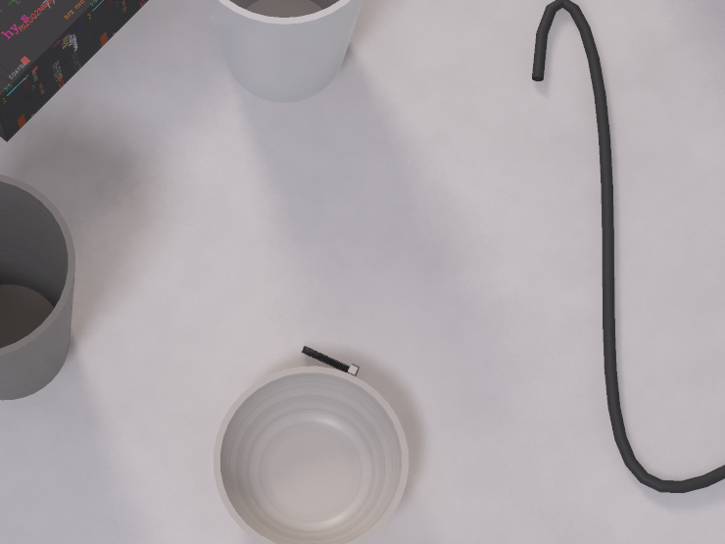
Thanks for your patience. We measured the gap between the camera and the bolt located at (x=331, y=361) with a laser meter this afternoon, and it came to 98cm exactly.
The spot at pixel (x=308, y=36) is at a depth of 93.6cm.
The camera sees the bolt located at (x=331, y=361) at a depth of 98cm.
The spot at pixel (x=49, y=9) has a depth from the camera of 98.5cm.
